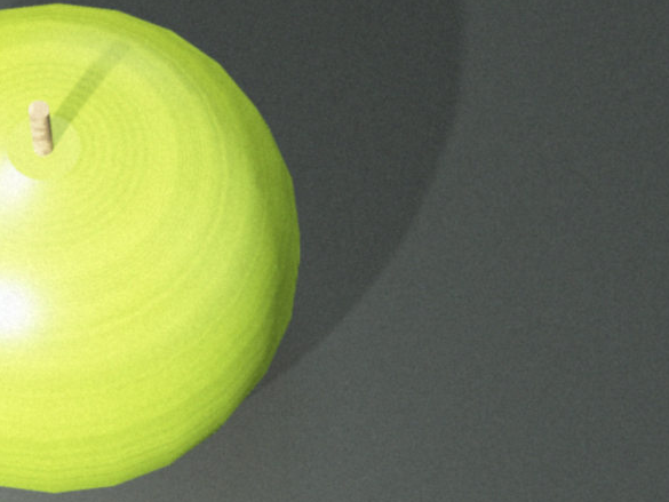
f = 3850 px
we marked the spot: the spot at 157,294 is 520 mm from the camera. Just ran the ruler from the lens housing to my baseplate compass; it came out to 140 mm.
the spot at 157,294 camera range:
520 mm.
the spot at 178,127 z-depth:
527 mm.
